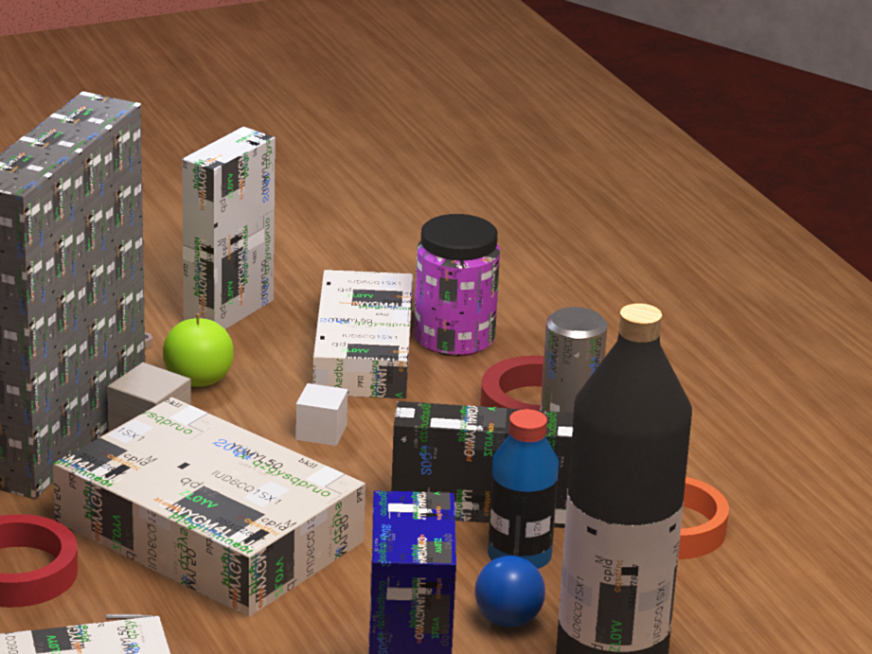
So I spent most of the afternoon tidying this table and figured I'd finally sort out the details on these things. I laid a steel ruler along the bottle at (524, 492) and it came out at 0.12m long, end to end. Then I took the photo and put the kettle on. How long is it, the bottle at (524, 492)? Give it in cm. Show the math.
True span ~ 12.0 cm (given)
Answer: 12.0 cm
